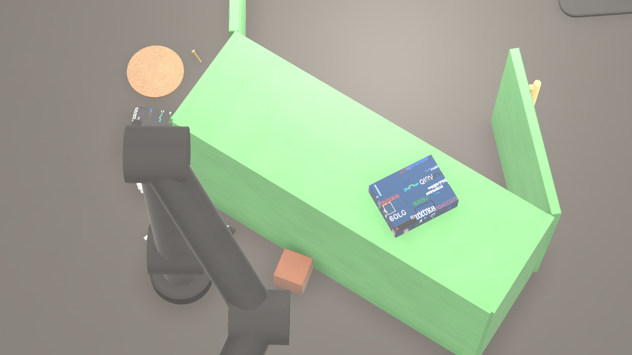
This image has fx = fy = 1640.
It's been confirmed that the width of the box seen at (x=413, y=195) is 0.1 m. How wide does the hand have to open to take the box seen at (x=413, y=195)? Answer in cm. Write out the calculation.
Actual size = 10.0 cm (your figure)
So the width is 10.0 cm.
